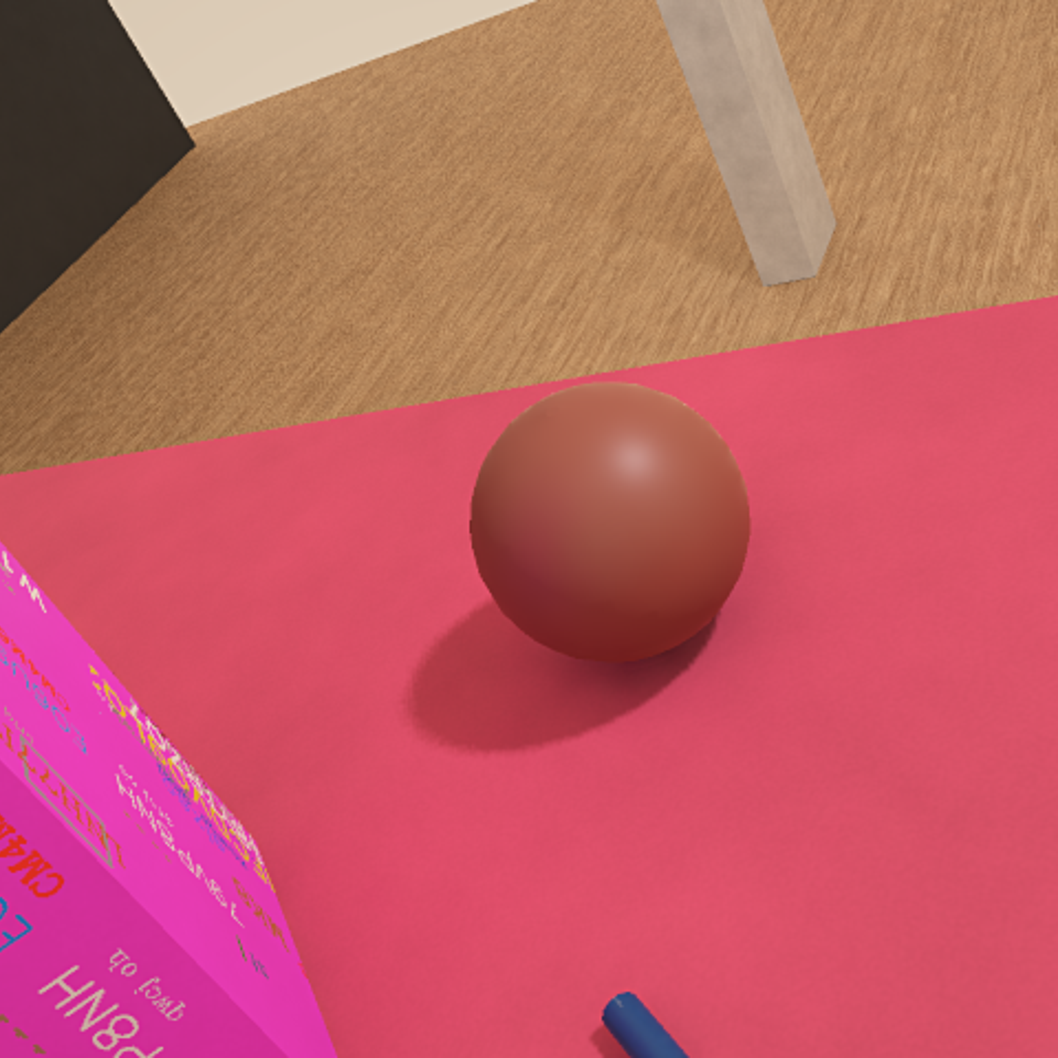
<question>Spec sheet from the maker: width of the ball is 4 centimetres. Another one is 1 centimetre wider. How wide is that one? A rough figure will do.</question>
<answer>5 centimetres</answer>
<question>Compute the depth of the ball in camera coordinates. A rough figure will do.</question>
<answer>approximately 17 centimetres</answer>
